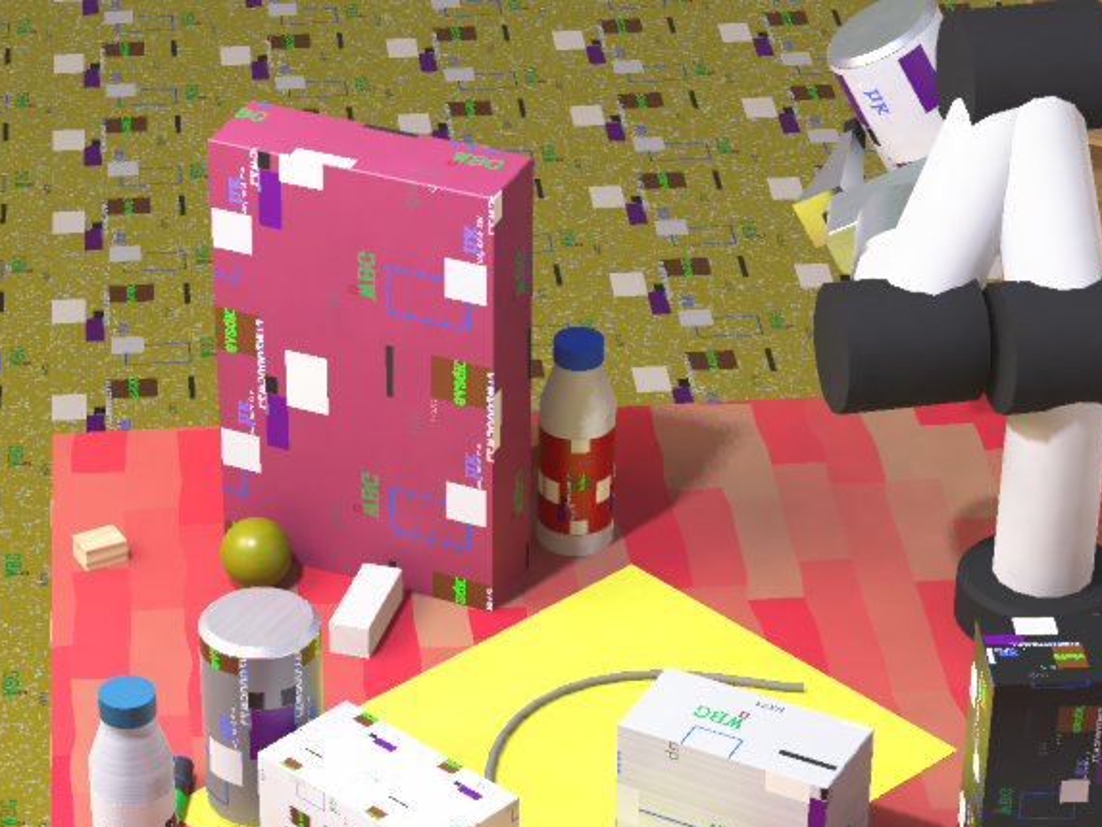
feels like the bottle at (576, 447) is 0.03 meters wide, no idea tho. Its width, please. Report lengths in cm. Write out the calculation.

Depth ≈ 229.7 cm
Endpoints: (539, 441), (614, 441)
Size in the image = 614 - 539 = 75 px
Focal length ≈ 3860 px
Actual size = depth · size in the image / focal length = 229.7 · 75 / 3860 = 4.5 cm
